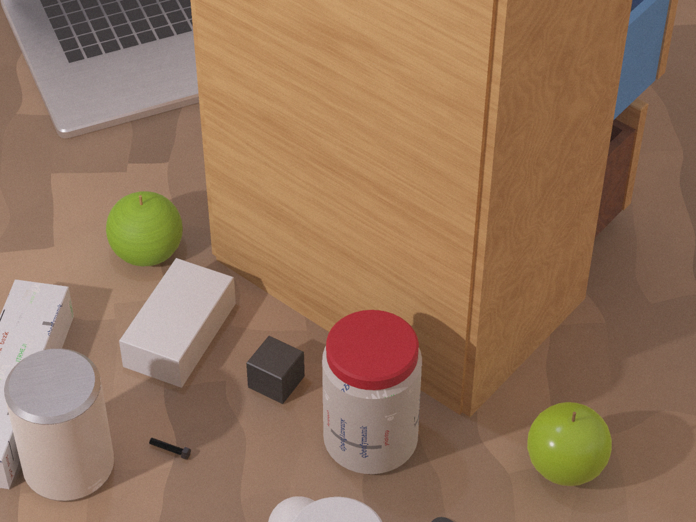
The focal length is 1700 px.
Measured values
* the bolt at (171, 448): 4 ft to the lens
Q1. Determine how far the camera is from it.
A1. No need to estimate: it's 4 ft.

